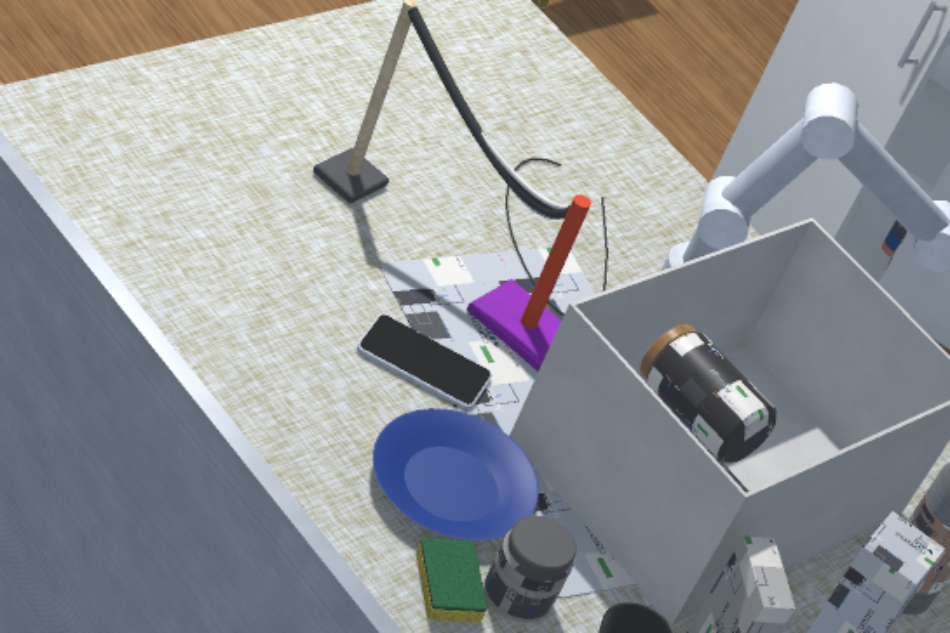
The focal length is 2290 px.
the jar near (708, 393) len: 0.16 meters
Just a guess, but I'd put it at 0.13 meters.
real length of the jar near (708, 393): 0.16 meters
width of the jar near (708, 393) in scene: 0.08 meters
